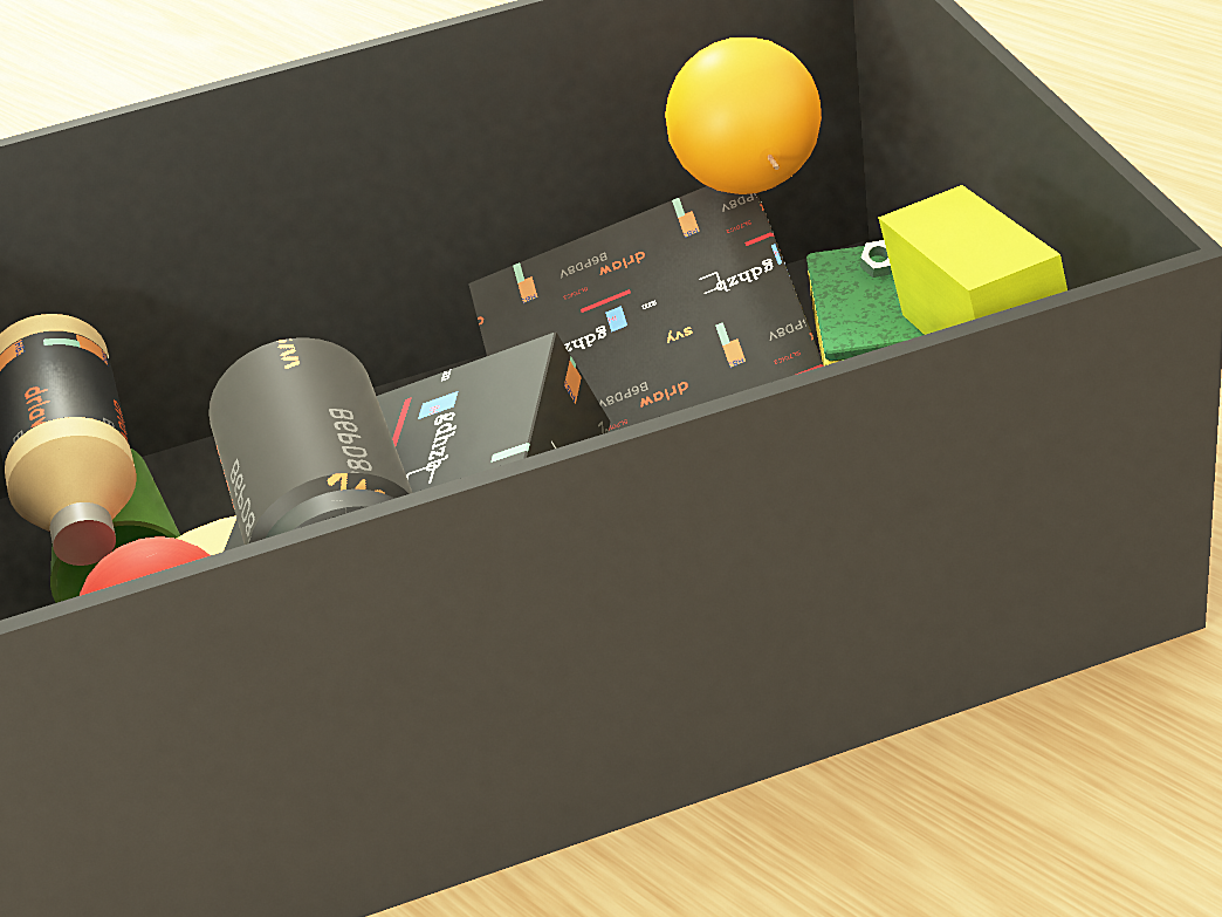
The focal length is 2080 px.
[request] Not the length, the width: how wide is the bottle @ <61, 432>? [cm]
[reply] 6.1 cm
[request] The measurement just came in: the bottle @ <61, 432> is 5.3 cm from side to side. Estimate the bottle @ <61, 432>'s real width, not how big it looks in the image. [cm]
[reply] 5.3 cm
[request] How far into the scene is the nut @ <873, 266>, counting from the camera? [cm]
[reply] 91 cm
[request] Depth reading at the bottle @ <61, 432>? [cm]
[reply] 88.8 cm
